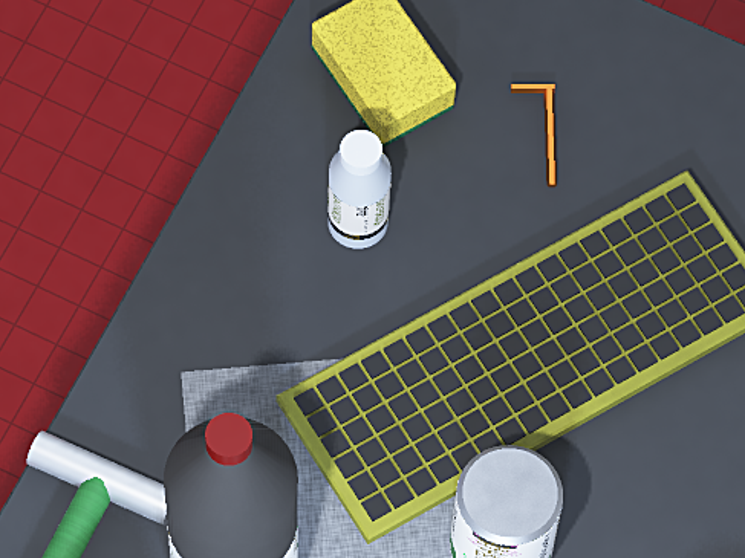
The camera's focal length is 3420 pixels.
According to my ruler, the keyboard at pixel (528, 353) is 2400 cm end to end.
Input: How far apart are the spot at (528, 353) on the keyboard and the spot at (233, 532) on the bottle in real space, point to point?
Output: ~38 cm
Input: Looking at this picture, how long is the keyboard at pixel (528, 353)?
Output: 2400 cm can't be right. It looks like about 36 cm.
